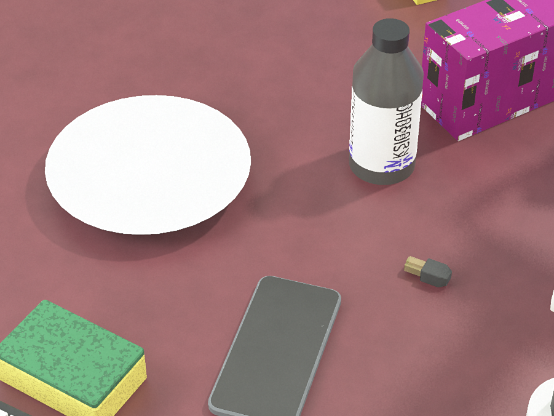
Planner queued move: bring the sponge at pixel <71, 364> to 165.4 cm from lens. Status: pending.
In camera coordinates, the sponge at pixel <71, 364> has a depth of 104.1 cm.
